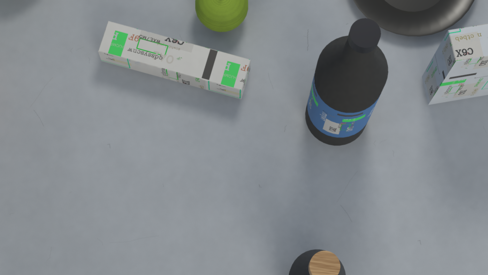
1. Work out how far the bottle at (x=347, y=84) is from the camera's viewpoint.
1141 mm.
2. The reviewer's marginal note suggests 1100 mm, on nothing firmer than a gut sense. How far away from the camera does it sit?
1141 mm.
